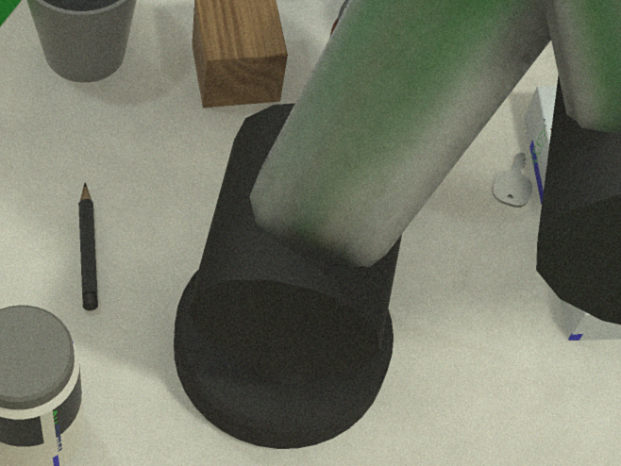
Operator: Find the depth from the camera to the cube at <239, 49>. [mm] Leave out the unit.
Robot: 935
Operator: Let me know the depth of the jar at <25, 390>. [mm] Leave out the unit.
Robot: 728
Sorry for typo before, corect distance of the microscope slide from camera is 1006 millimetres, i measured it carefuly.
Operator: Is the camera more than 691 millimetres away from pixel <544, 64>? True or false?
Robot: true
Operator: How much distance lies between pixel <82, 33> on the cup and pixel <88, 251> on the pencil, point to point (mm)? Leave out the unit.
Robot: 147
